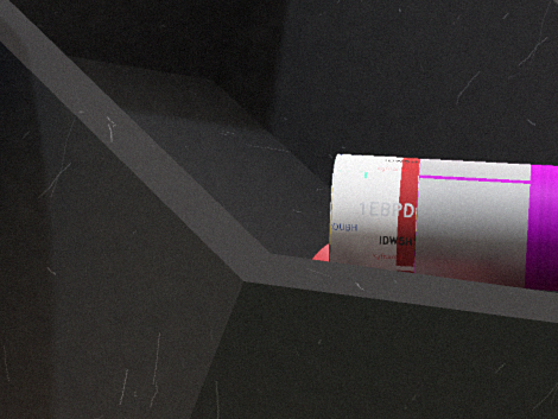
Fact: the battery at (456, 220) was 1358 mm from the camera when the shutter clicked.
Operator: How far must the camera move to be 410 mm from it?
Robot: It works out to 948 mm.
